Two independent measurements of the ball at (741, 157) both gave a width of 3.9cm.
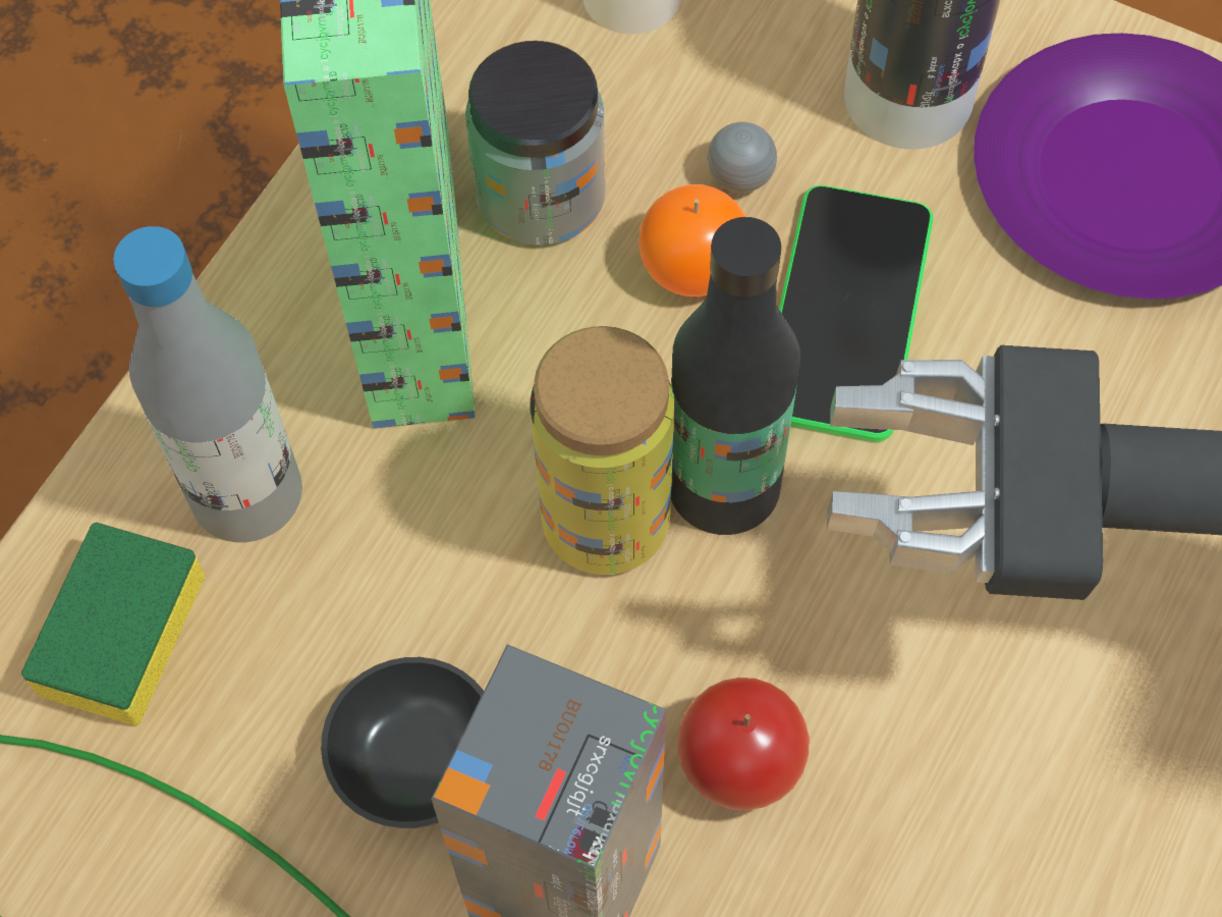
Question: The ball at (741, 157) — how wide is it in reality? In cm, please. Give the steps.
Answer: Actual size ≈ 3.9 cm (from the question)
So the width is 3.9 cm.
